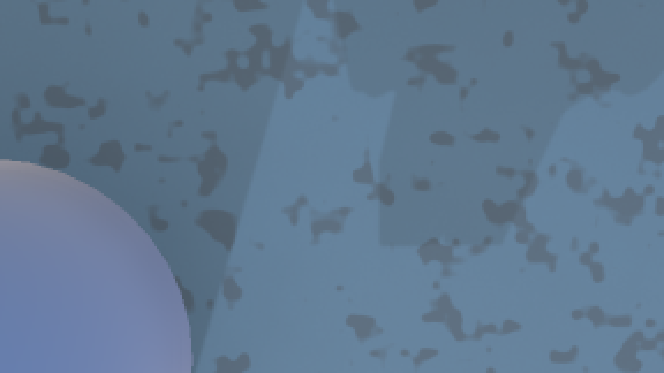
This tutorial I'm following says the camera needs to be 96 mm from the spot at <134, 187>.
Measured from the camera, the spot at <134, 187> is 180 mm away.
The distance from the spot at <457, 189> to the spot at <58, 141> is 81 mm.
